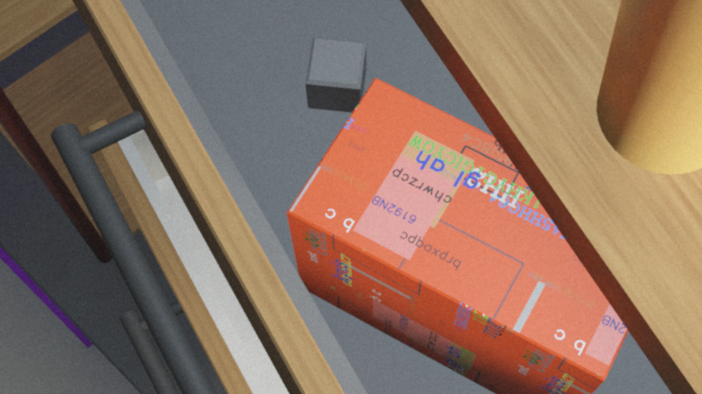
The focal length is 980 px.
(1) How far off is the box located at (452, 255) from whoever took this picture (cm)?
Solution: ~33.3 cm
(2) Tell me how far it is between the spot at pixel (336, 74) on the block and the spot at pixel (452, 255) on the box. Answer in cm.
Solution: ~12.7 cm
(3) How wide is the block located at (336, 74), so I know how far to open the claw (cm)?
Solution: ~2.5 cm
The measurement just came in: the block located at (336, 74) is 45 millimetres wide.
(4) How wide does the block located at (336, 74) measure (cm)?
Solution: 4.5 cm
